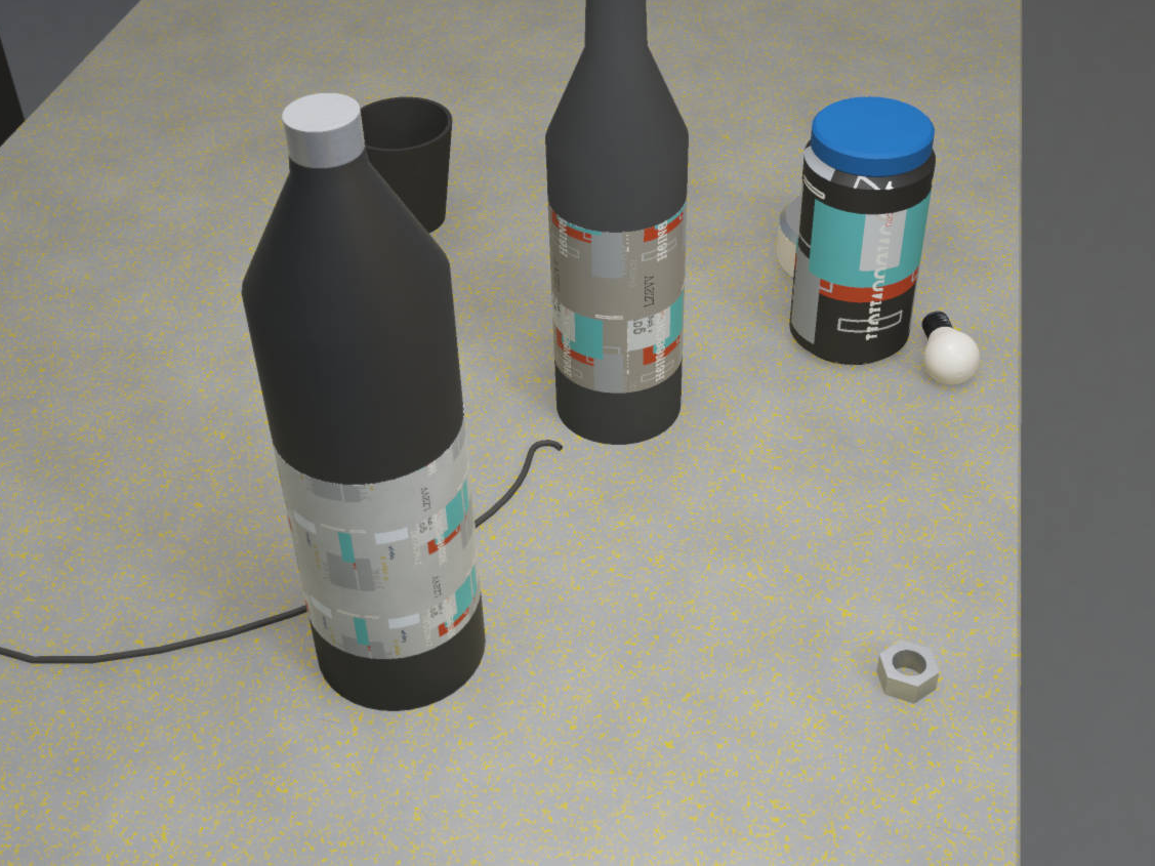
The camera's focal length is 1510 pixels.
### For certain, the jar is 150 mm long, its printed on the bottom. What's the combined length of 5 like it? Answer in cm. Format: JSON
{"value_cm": 75}

